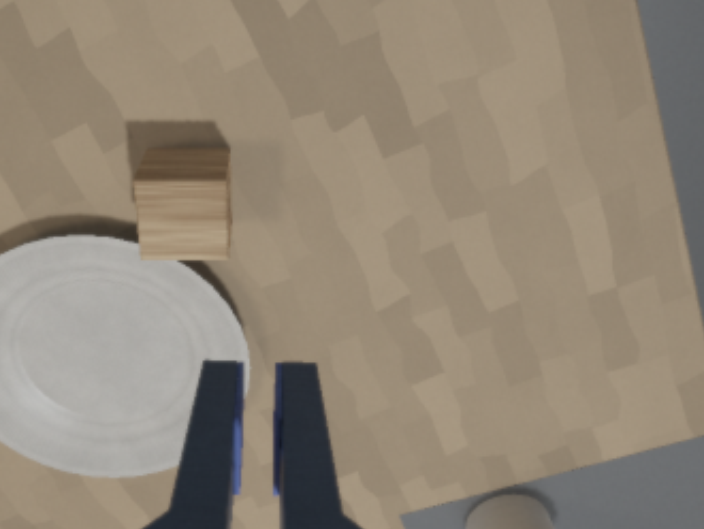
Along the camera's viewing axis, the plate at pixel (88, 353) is 45.2 centimetres out.
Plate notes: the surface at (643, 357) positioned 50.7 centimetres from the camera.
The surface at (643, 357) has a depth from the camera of 50.7 centimetres.
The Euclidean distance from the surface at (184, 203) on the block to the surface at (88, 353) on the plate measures 16 centimetres.
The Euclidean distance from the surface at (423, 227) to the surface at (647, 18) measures 89.6 centimetres.
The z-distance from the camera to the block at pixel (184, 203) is 35.6 centimetres.
